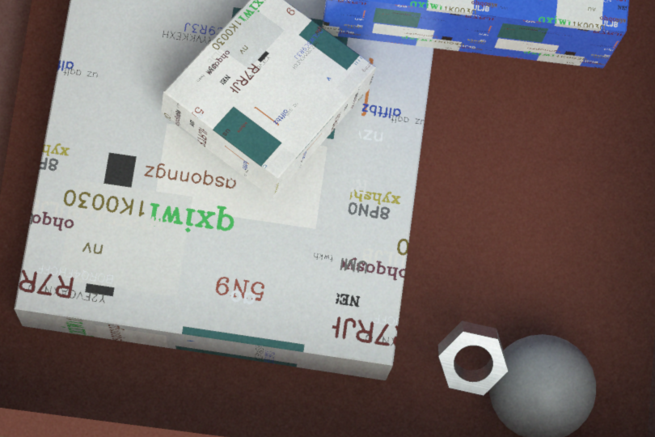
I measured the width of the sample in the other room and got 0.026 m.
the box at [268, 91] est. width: 0.08 m
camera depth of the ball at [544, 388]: 1.073 m
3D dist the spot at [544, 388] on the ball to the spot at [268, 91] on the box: 0.213 m
